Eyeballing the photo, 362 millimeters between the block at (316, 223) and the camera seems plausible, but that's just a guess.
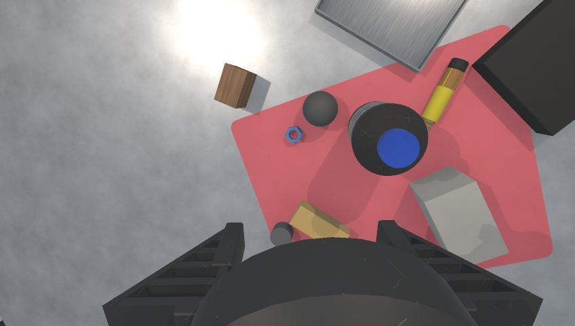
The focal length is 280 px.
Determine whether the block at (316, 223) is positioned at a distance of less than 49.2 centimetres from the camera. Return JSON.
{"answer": true}
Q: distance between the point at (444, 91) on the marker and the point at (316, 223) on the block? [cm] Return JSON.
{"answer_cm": 21.8}
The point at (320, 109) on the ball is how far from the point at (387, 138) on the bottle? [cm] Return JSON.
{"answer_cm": 11.7}
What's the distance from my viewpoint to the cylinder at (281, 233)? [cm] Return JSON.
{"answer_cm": 38.7}
